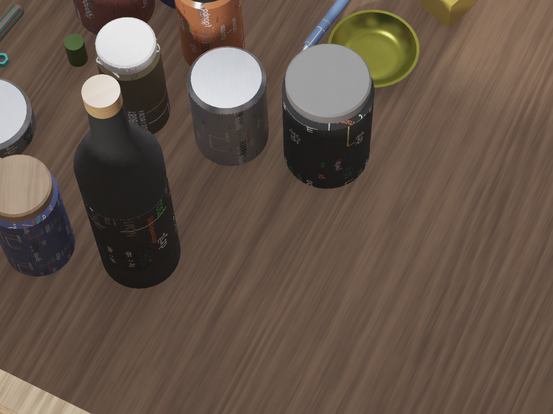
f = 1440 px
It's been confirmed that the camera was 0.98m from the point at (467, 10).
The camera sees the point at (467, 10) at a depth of 0.98m.
